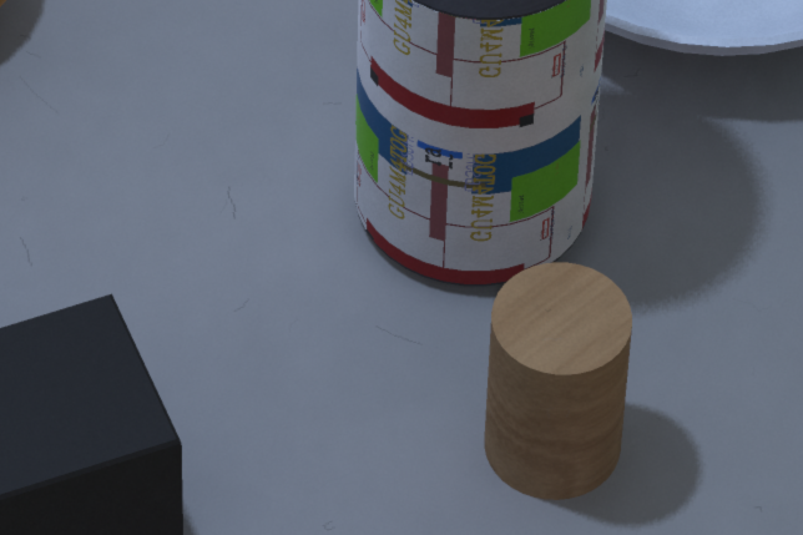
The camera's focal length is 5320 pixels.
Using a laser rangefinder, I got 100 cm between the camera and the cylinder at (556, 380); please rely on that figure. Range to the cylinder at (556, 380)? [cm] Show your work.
Depth = 100.0 cm (from the question)
Answer: 100.0 cm
